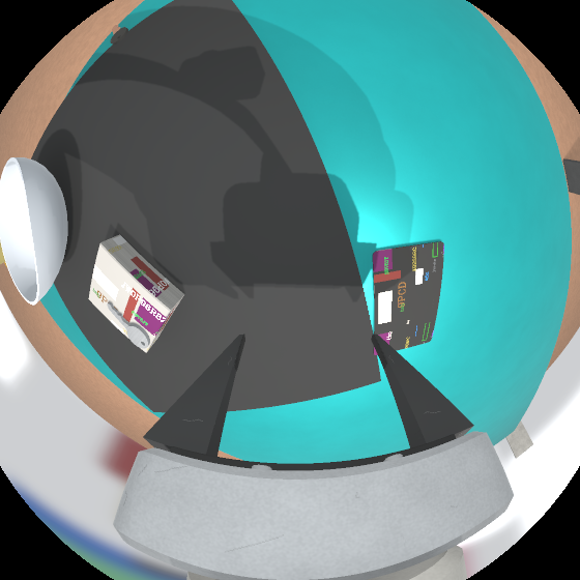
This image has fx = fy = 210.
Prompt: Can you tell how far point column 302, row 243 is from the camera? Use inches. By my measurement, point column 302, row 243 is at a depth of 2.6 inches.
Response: 2.6 inches

